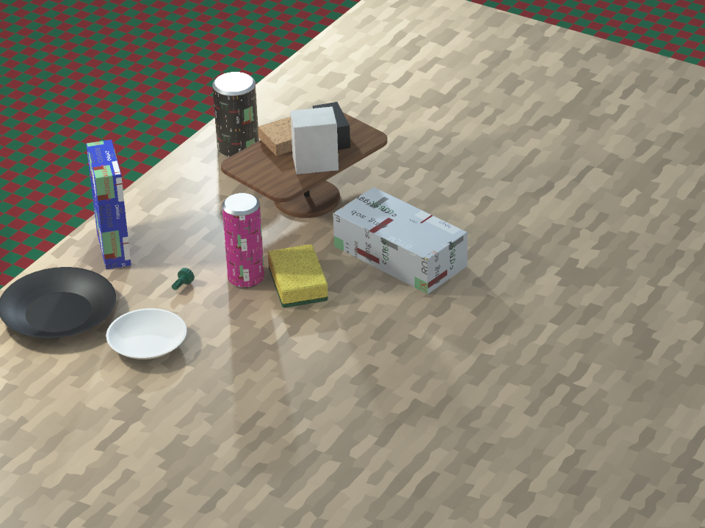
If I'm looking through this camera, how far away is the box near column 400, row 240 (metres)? Approximately 3.04 m.
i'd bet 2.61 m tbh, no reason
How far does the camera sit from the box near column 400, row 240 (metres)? Approximately 3.04 m.
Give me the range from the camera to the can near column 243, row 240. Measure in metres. Approximately 3 m.
